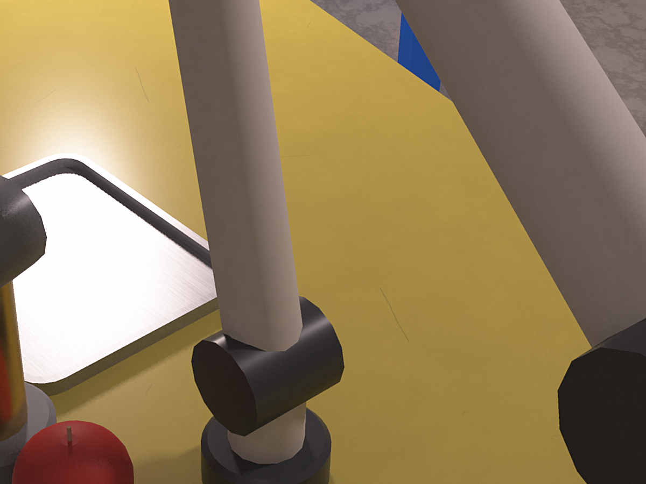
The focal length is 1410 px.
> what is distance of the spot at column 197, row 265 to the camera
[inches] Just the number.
41.2
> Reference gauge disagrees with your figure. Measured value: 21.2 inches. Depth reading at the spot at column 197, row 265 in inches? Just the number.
21.2
